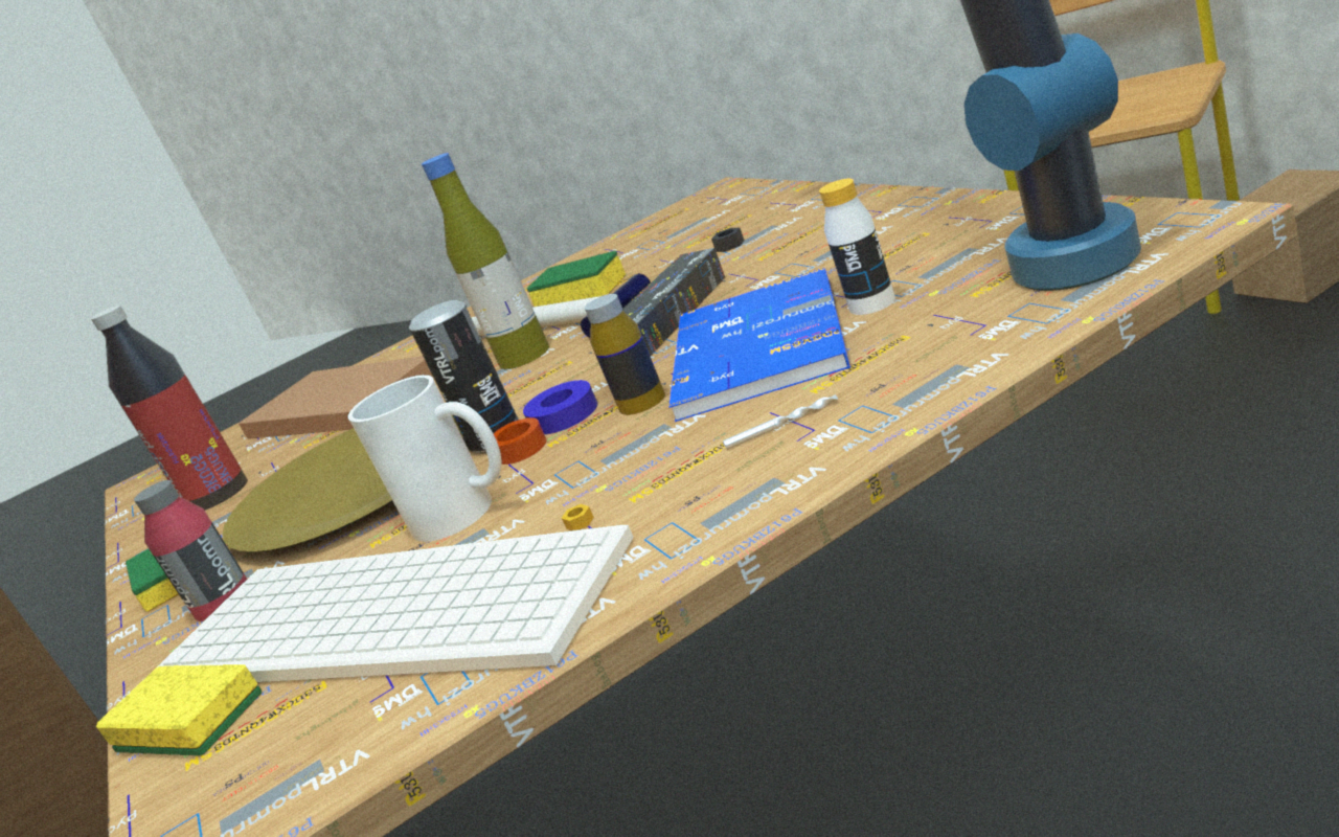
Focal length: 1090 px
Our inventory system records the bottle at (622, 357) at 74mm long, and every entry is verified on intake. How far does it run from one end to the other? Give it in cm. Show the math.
Real size ≈ 7.4 cm (as stated)
There's nothing to calculate: the length is 7.4 cm.
